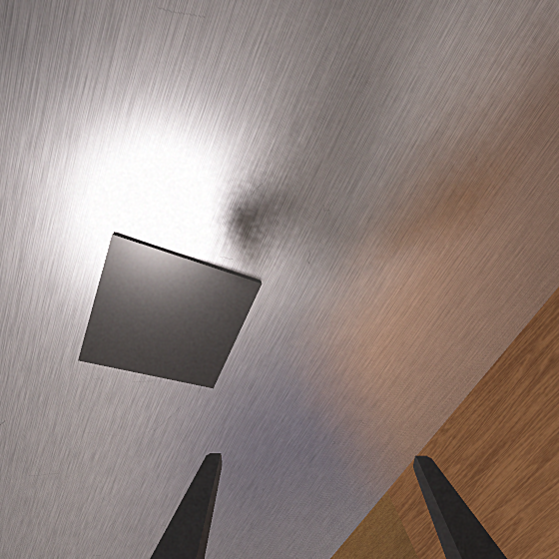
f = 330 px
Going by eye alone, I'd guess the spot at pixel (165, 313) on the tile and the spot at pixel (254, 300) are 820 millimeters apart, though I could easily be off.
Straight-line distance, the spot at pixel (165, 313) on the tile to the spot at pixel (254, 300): 55 millimeters.
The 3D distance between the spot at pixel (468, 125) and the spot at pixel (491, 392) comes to 480 millimeters.
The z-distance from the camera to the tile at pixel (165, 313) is 203 millimeters.
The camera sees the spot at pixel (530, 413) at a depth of 463 millimeters.
